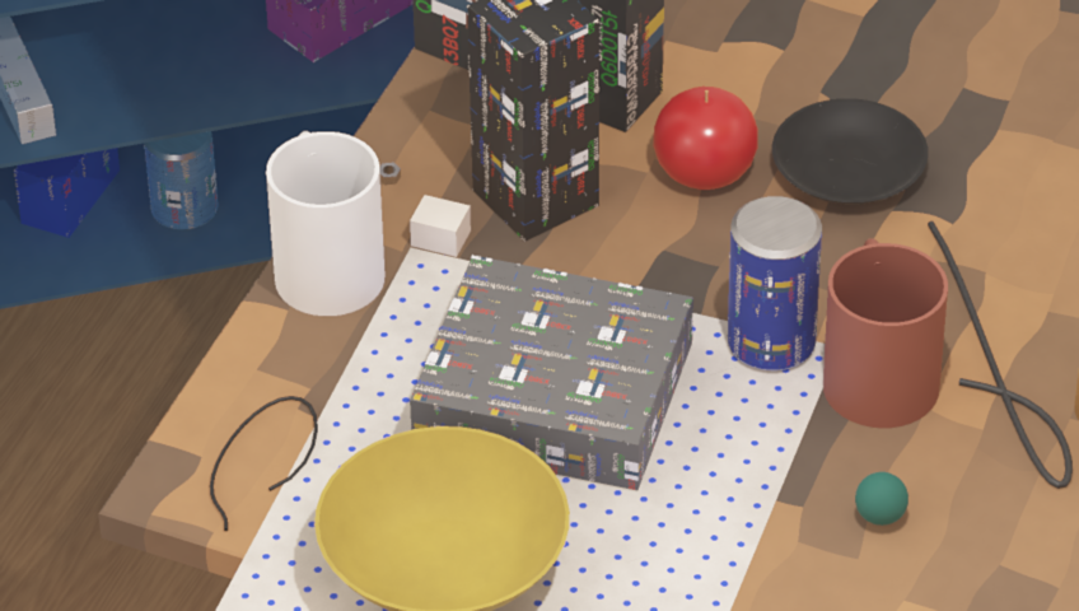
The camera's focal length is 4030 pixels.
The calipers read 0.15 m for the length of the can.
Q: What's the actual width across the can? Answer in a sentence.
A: Measured across, the can comes to 0.07 m.
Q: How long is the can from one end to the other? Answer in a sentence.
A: The span of the can along its longest direction is 0.15 m.
